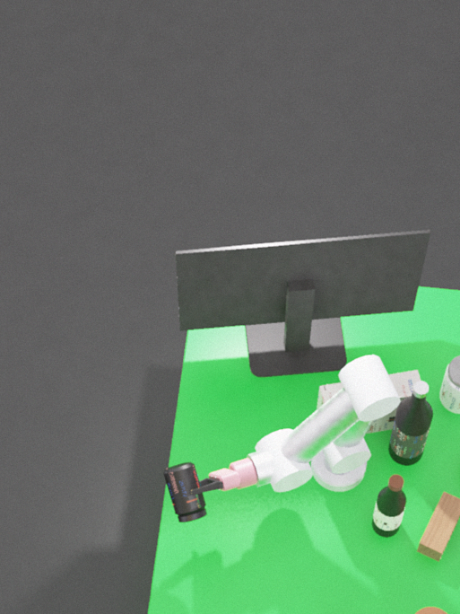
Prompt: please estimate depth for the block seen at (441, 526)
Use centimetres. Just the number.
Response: 317

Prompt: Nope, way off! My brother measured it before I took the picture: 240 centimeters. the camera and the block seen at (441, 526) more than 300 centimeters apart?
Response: Nope.

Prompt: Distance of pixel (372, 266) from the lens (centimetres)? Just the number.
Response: 241

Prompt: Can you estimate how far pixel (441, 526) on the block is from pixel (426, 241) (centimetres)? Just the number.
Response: 45

